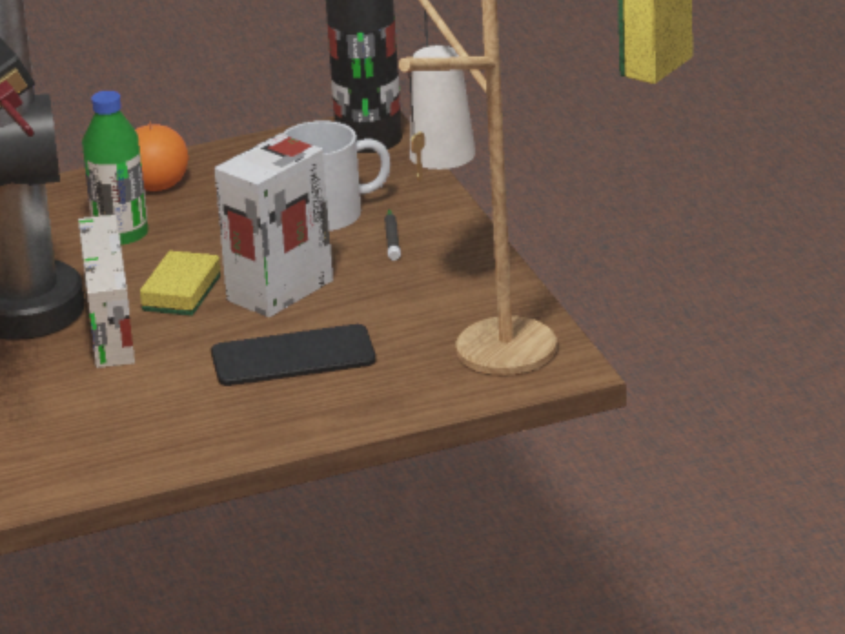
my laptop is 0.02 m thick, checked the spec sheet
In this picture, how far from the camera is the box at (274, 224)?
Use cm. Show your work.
True size ~ 17.6 cm
Edges: (267, 140), (280, 309)
Size in the image = sqrt((280 - 267)**2 + (309 - 140)**2) = 169 px
Focal length ~ 3380 px
Distance from the camera = focal length * true size / size in the image = 3380 * 17.6 / 169 = 352.0 cm
